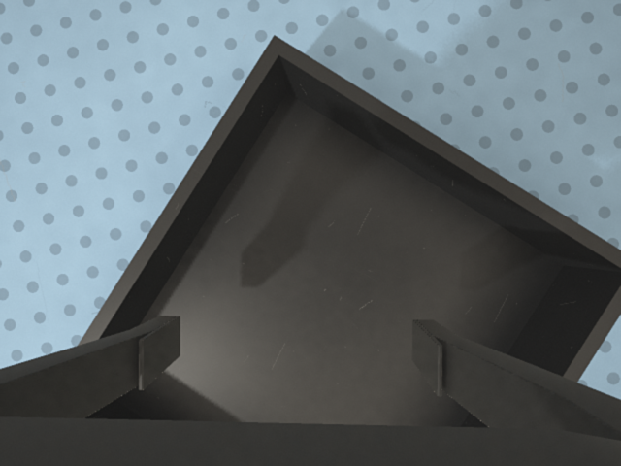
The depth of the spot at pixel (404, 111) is 21.1 centimeters.
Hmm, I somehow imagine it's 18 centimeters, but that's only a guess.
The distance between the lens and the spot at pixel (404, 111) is 21.1 centimeters.
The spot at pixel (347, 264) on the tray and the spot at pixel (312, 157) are 6.5 centimeters apart.
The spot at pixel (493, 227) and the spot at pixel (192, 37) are 20.9 centimeters apart.
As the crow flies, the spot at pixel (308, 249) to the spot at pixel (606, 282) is 14.7 centimeters.
